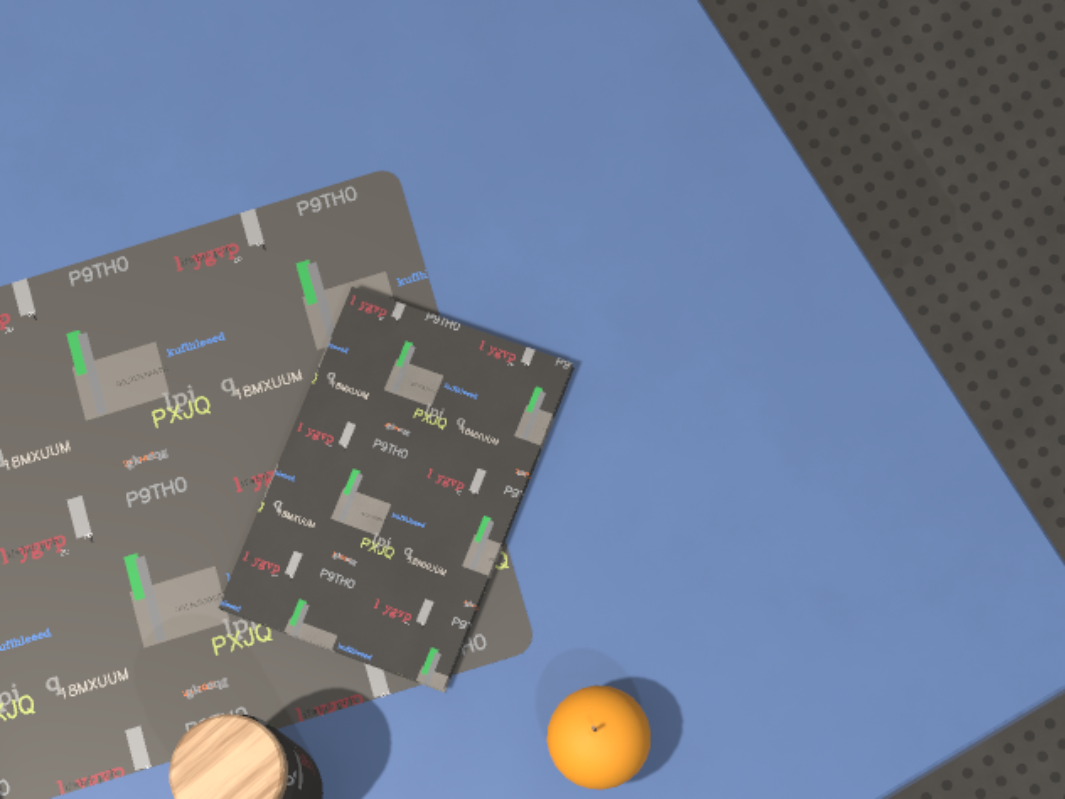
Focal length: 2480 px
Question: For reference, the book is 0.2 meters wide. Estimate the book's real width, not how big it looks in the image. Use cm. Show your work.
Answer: Physical size ≈ 20.0 cm (from the question)
No estimate is needed, so the answer is 20.0 cm.
